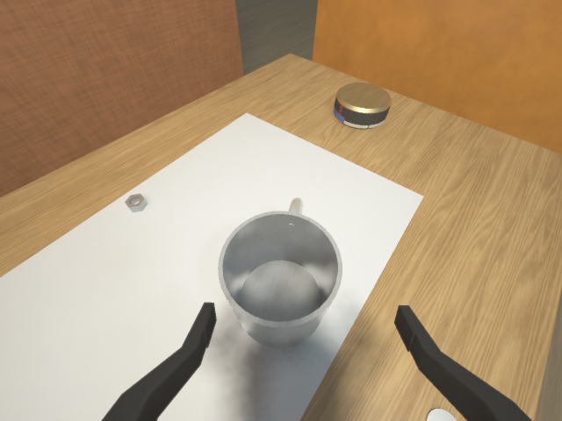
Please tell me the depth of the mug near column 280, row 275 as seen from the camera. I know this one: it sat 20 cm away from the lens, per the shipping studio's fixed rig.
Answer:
20 cm
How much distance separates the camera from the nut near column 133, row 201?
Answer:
24.5 cm
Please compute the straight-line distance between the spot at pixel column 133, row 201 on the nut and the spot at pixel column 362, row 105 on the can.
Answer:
27.8 cm
